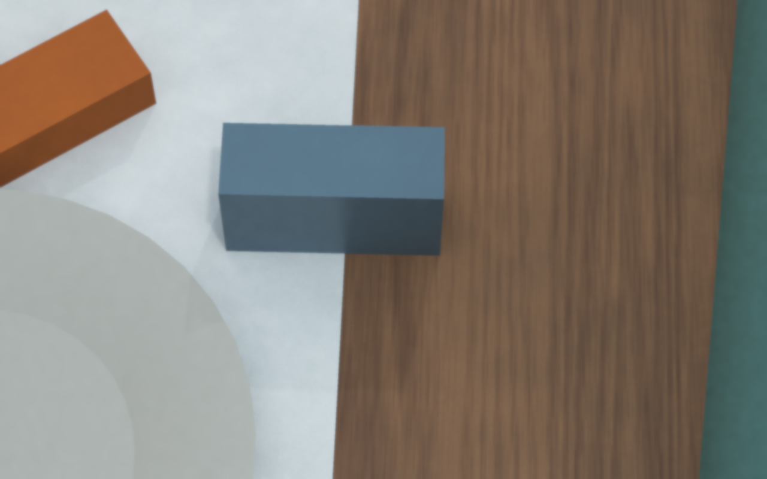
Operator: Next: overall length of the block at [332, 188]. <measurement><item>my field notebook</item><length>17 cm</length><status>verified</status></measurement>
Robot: ~8.7 cm
